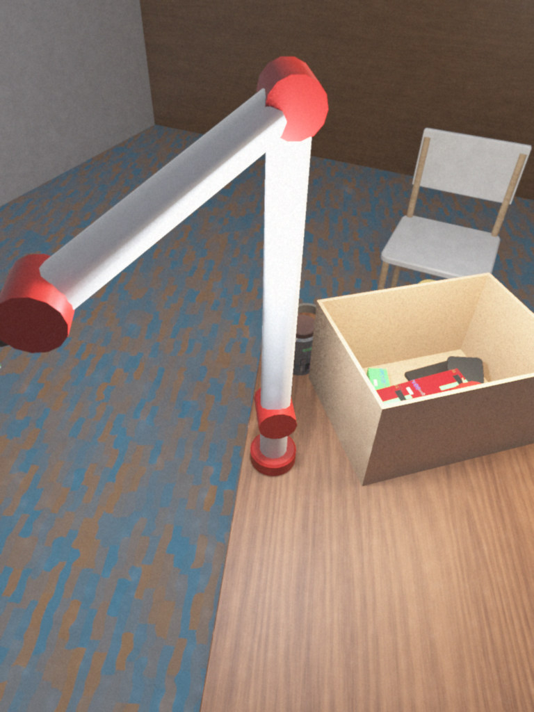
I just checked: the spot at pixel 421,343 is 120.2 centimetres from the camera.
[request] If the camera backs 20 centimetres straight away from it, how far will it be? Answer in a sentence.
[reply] It works out to 140.2 centimetres.
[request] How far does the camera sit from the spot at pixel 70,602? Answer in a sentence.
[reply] Along the camera's viewing axis, the spot at pixel 70,602 is 152.5 centimetres out.
